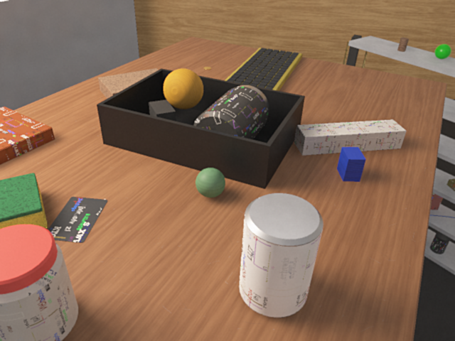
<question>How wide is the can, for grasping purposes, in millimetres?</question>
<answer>69 millimetres</answer>
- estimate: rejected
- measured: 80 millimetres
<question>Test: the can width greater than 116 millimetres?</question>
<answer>no</answer>
